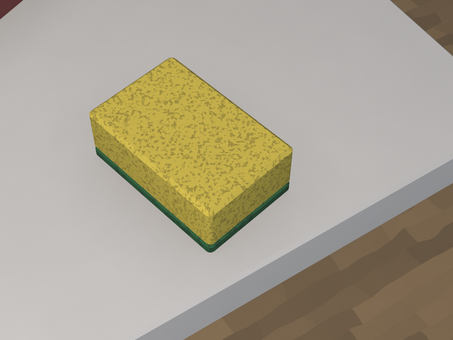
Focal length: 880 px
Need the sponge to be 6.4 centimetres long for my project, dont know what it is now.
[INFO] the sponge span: 9 centimetres
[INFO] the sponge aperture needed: 6.3 centimetres
